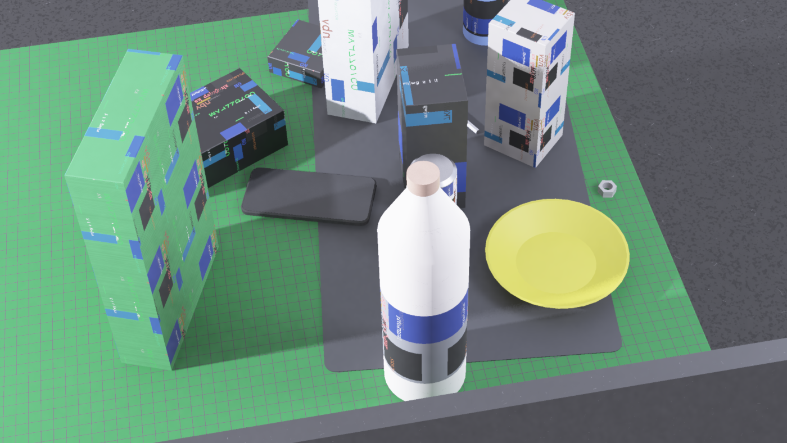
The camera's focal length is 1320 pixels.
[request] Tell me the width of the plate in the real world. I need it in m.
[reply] 0.16 m.
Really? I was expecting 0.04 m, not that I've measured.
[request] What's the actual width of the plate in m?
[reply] 0.16 m.
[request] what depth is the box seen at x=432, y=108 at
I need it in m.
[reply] 1.45 m.
